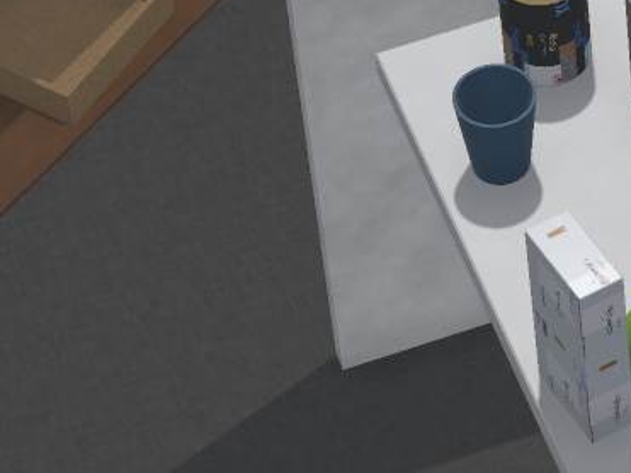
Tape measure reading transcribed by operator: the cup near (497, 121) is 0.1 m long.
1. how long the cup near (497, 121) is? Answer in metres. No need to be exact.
0.1
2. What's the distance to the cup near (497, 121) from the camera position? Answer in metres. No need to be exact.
4.8
